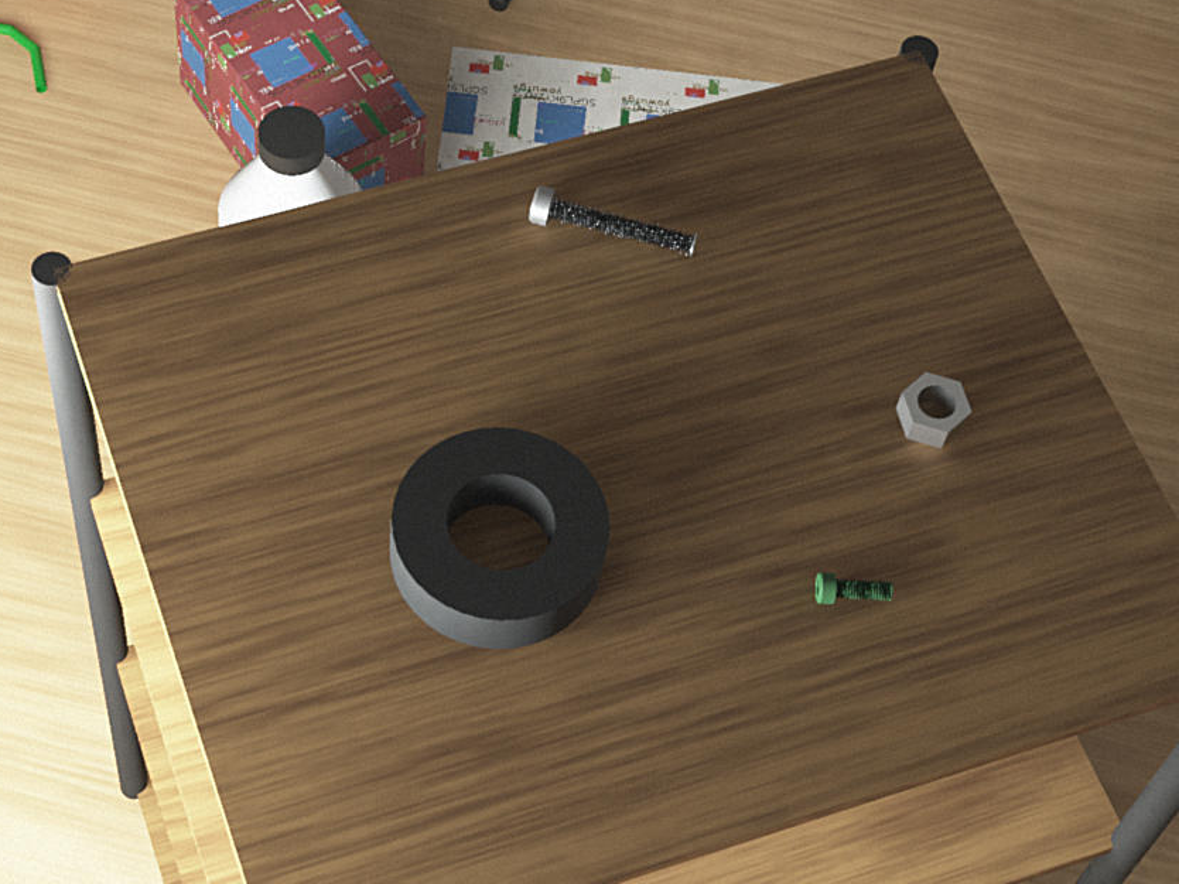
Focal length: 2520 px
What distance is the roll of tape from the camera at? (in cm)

72.9 cm

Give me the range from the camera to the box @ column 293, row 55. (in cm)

129.3 cm

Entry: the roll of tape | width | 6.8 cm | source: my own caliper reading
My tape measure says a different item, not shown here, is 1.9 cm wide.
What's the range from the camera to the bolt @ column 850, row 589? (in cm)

79.7 cm

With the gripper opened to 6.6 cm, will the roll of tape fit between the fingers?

nope

